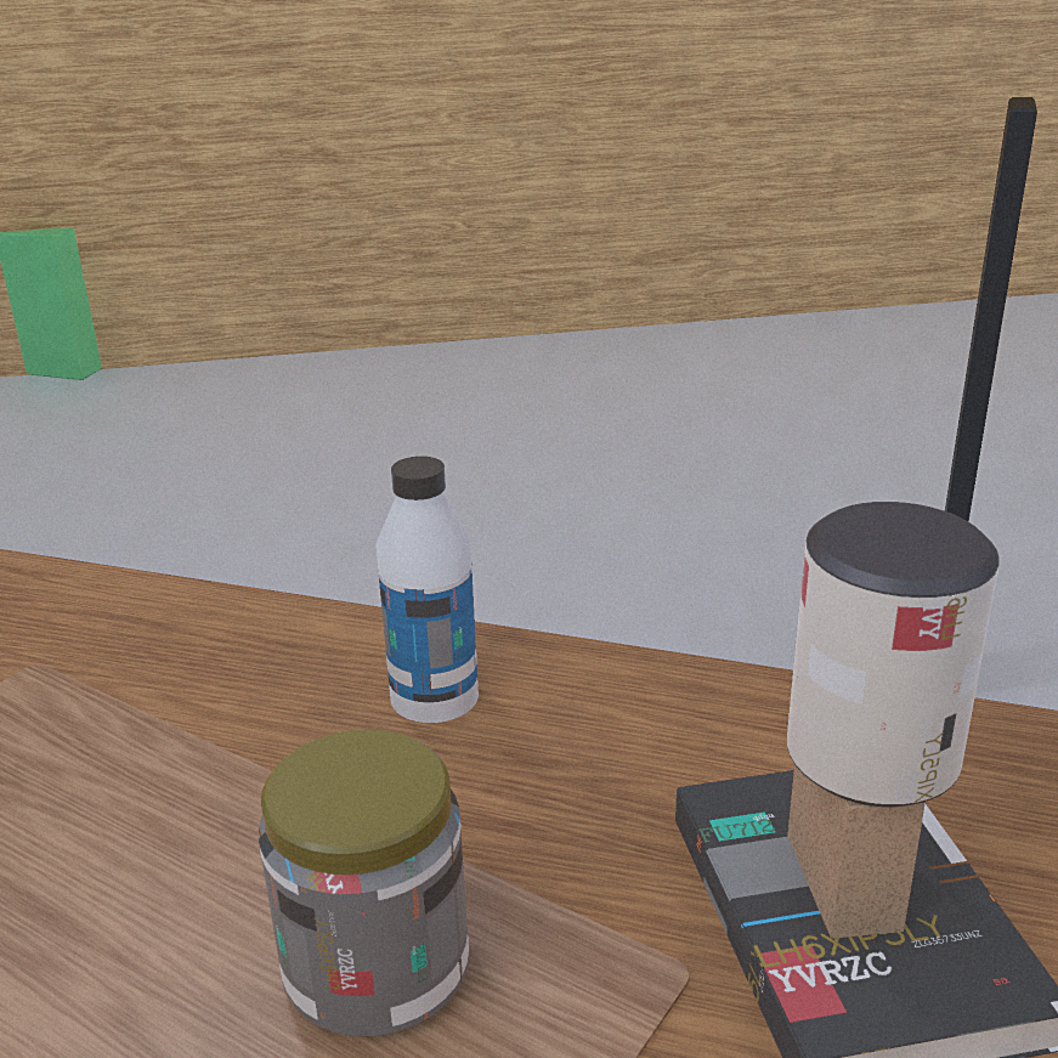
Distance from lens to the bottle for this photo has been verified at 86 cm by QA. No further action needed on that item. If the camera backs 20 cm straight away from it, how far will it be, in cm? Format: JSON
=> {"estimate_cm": 106}
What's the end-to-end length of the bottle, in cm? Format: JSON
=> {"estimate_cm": 19.9}
